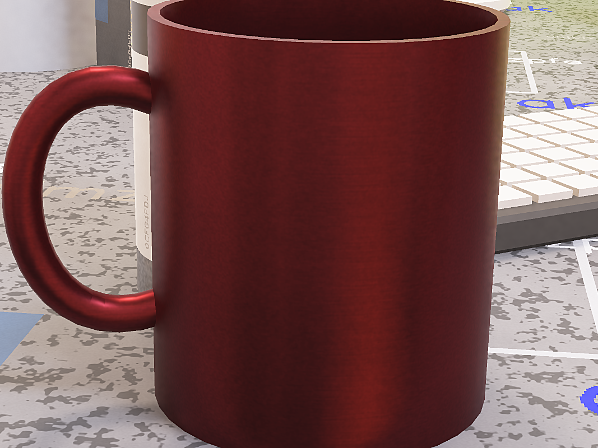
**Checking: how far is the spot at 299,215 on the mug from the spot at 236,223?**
Somewhere around 0.6 in.

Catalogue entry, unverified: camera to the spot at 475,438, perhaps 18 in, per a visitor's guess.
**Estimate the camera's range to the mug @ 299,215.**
11.1 in or so.

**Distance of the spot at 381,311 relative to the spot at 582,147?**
About 10.5 in apart.

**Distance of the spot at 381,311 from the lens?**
11.4 in, roughly.

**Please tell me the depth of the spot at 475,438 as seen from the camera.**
I'd say 12.4 in.

